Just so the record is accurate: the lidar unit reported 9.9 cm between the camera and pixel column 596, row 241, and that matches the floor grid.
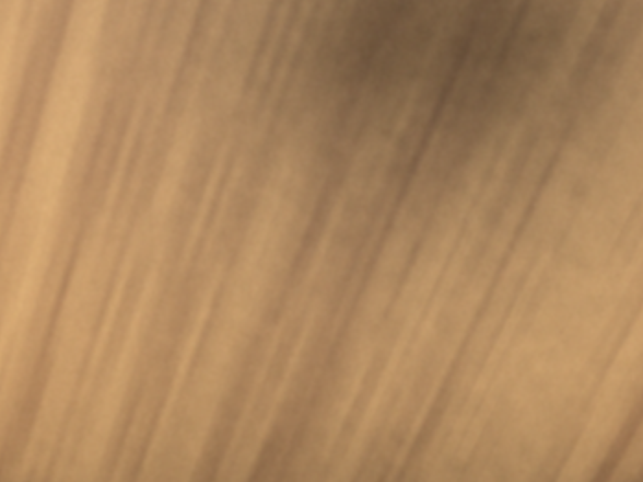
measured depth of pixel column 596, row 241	9.9 cm
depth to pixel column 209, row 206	10.2 cm
